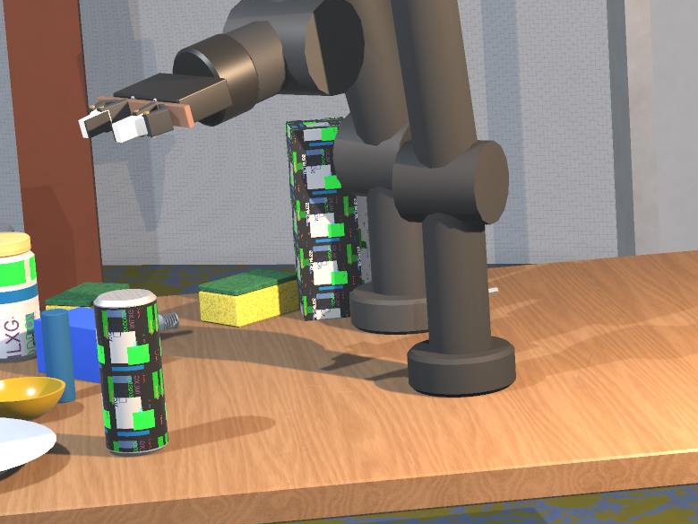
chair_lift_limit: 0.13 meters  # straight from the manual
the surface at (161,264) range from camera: 5.9 meters.
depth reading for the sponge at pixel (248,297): 2.37 meters.
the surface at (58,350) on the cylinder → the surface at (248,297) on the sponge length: 0.31 meters.
